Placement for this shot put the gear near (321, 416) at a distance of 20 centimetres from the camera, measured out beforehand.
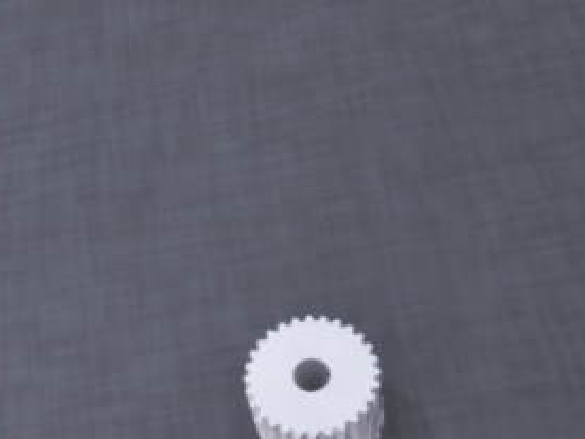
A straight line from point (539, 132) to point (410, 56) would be 3.4 centimetres long.
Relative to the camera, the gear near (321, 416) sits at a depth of 20 centimetres.
